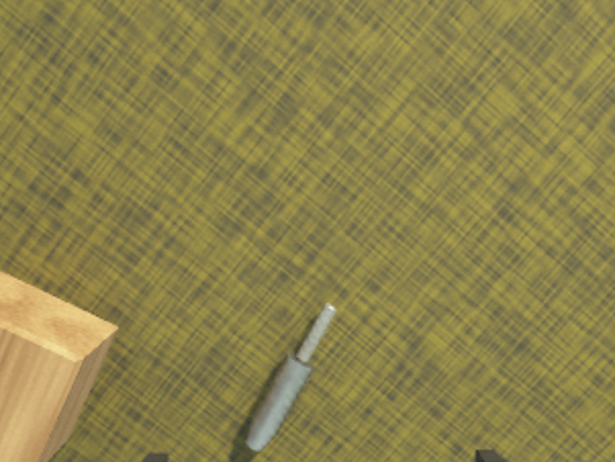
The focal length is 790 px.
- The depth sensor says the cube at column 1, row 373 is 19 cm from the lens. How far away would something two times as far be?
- 38 cm
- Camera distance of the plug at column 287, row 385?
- approx. 22 cm
